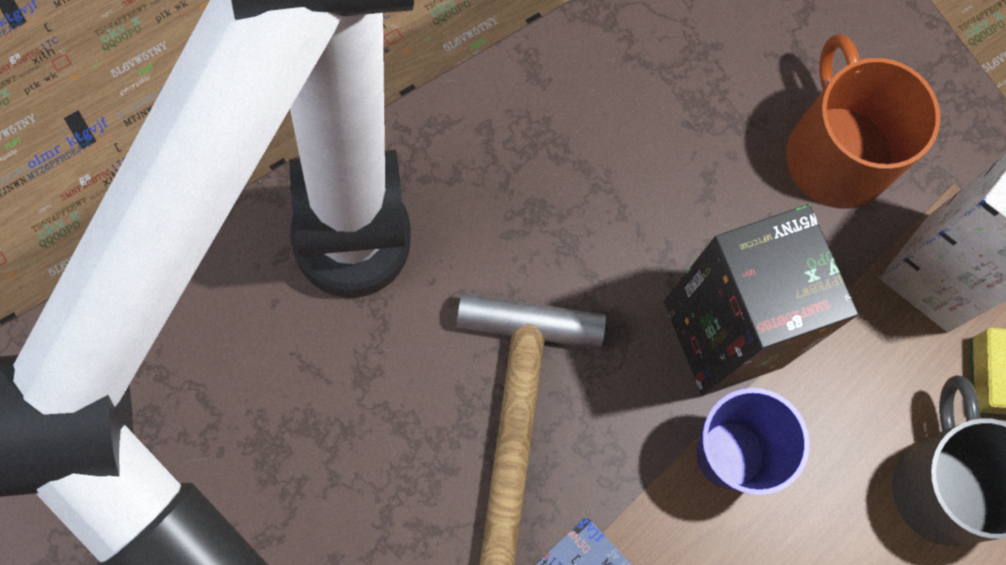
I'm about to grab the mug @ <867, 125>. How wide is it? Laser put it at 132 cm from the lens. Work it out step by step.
Distance ≈ 132.0 cm (from the question)
Edge pixels: (807, 110), (924, 154)
Apparent size = √((924 − 807)² + (154 − 110)²) = 125 px
Focal length ≈ 1500 px
True size = distance × apparent size / focal length = 132.0 × 125 / 1500 = 11.0 cm
